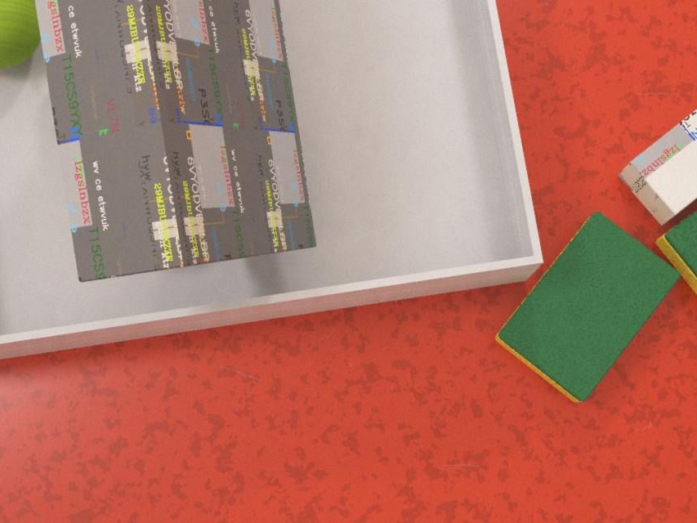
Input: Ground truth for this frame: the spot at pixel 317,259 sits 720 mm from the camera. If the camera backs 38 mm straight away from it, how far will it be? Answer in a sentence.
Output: That comes to 758 mm.
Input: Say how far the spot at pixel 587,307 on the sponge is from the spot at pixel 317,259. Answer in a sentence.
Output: It comes to 185 mm.
